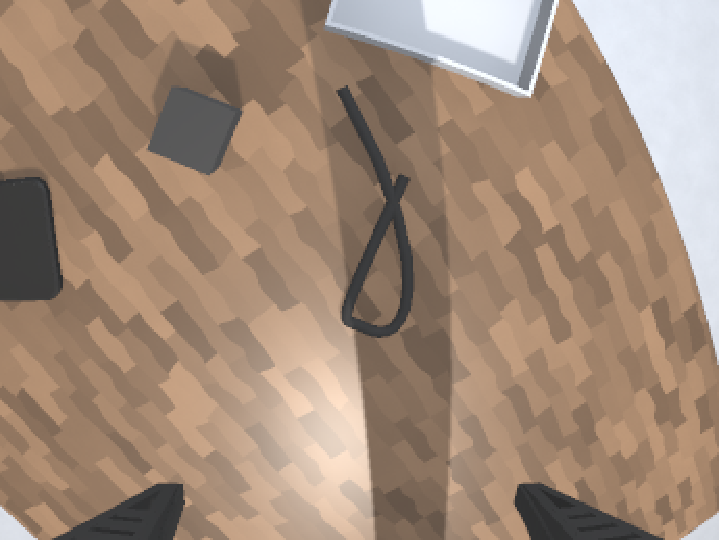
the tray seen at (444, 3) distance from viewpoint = 25.5 cm
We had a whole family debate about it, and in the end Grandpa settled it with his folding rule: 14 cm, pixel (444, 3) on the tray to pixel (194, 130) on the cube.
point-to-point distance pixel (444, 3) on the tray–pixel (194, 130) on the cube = 14 cm
